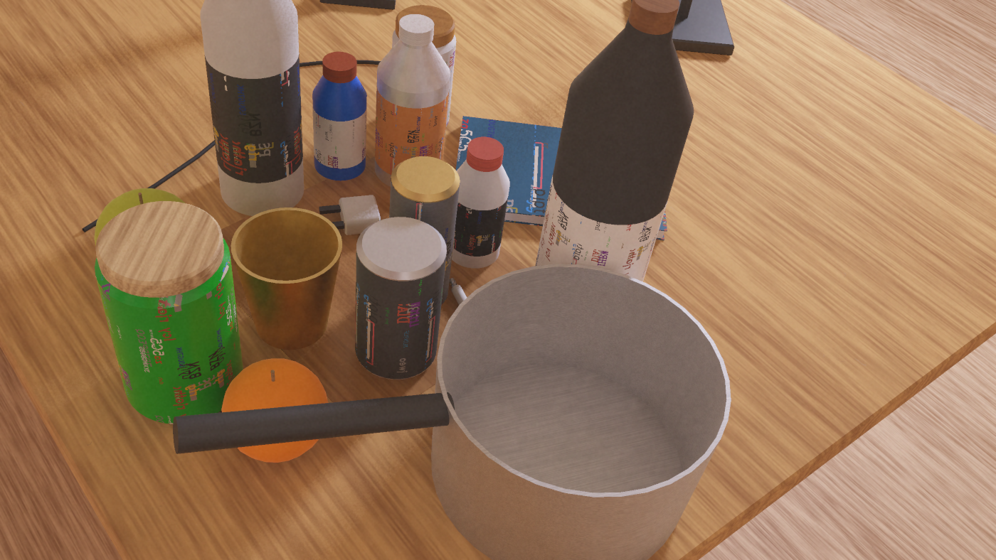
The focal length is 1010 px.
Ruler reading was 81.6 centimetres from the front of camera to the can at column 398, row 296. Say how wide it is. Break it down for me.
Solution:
Distance from the camera = 81.6 cm, as given
Edge pixels: (355, 296), (441, 299)
Span in the image = √((441 − 355)² + (299 − 296)²) = 86 px
True span = distance from the camera × span in the image ÷ focal length = 81.6 × 86 ÷ 1010 = 6.9 cm
